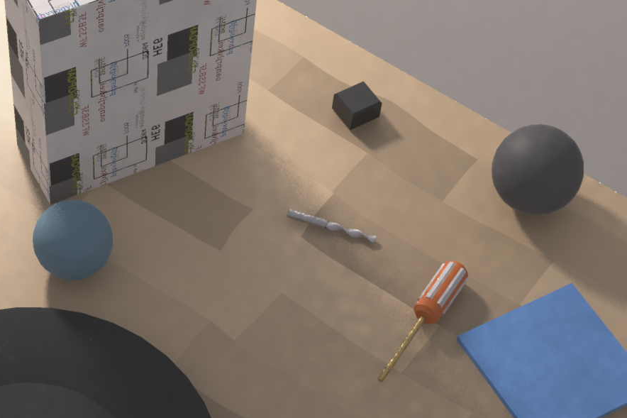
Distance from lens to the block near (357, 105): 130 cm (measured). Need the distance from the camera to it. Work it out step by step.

Distance ≈ 130.0 cm (given)
So the depth is 130.0 cm.
